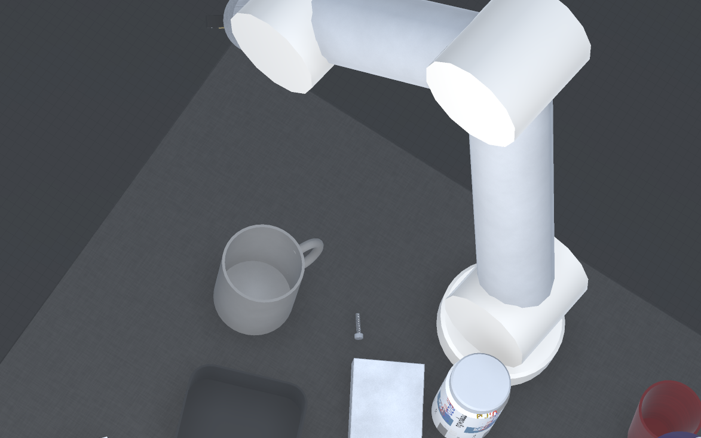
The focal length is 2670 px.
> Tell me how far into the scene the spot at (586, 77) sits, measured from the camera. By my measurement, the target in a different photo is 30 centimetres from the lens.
Looks like 399 centimetres.
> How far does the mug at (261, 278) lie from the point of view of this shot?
Estimated at 294 centimetres.
